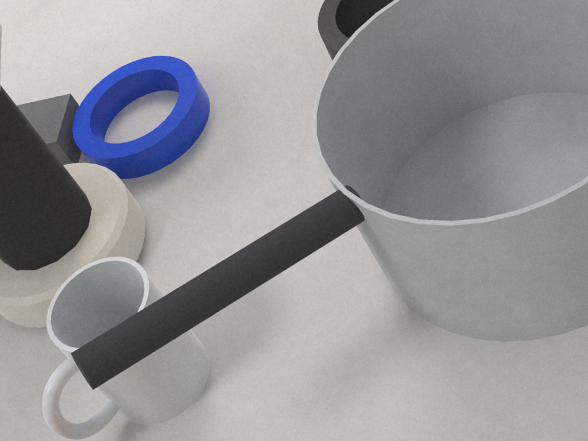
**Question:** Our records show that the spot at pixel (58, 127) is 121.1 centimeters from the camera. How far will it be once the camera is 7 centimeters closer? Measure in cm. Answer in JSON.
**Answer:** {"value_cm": 114.1}

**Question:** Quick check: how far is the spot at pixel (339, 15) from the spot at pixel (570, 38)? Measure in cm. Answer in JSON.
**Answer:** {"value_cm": 24.8}

